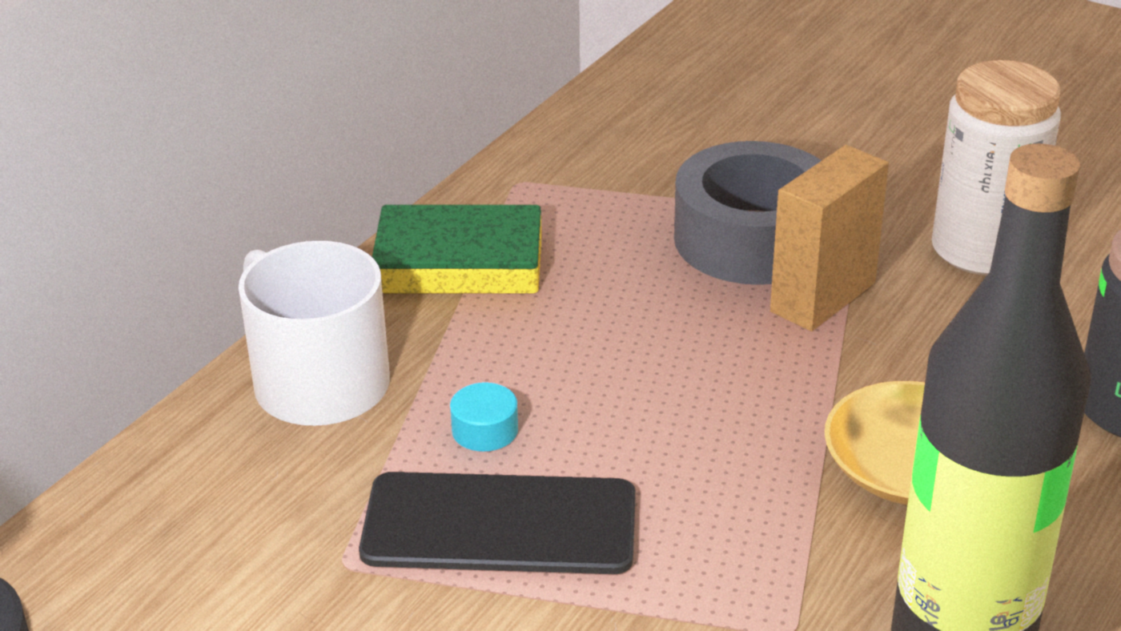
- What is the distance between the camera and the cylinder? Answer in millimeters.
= 1072
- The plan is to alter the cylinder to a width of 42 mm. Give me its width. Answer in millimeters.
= 40
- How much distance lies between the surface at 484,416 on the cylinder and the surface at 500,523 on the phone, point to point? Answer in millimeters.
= 81
